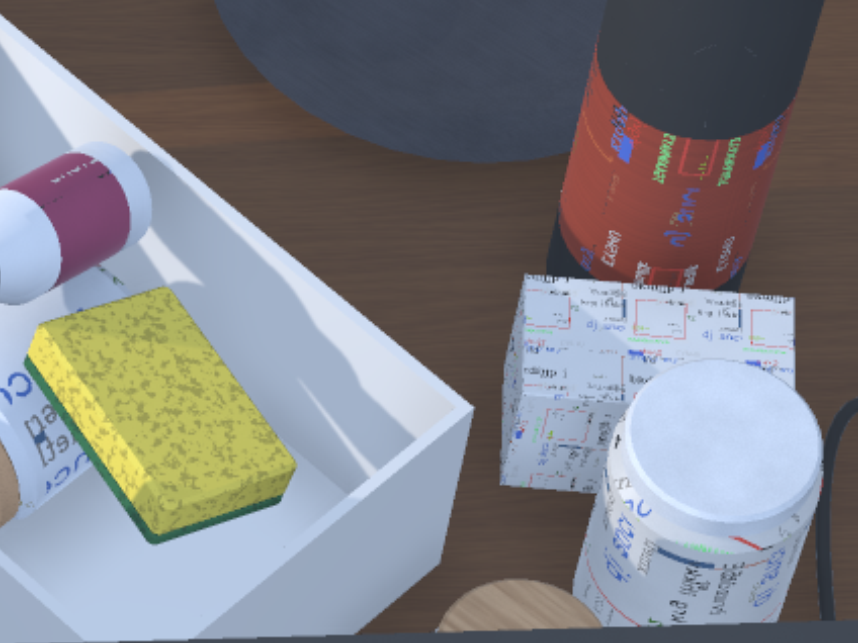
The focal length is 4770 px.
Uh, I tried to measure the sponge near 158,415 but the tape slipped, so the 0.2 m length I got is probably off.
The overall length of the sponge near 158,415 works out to 0.1 m.
